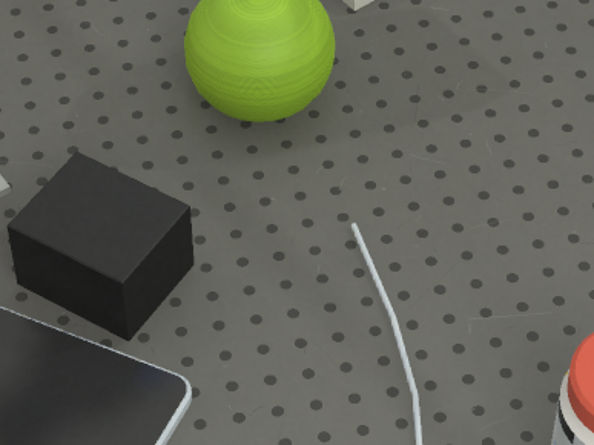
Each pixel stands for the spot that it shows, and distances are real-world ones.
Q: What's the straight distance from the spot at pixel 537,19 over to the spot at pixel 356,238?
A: 7.4 inches
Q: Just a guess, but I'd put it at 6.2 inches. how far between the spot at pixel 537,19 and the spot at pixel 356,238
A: 7.4 inches
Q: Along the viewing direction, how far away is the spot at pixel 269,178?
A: 40 inches
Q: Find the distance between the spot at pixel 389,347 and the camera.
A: 37.3 inches
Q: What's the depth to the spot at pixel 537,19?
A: 43 inches
